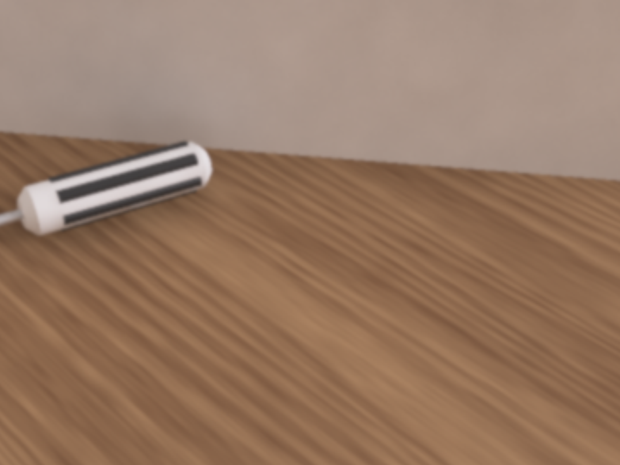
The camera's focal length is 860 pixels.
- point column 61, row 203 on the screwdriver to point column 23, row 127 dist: 6.1 centimetres
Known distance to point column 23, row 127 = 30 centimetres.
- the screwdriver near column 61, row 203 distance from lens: 25.1 centimetres
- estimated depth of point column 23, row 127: 30 centimetres
